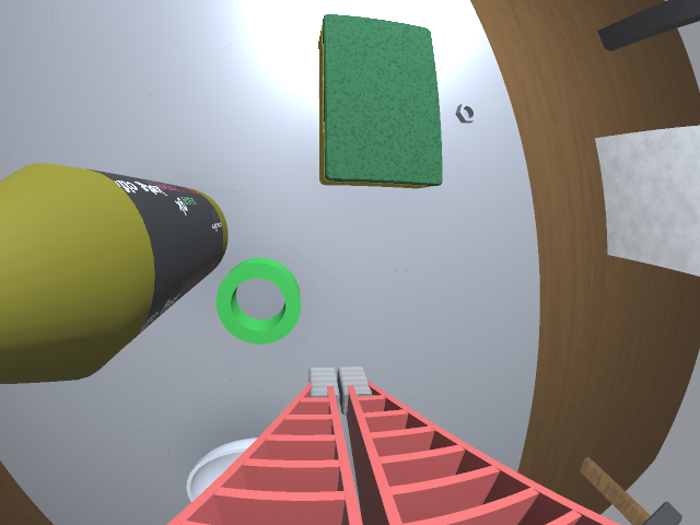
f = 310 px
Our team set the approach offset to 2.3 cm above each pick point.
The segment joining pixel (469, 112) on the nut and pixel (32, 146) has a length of 33.4 cm.
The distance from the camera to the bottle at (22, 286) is 3 cm.
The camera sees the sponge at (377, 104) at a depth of 15 cm.
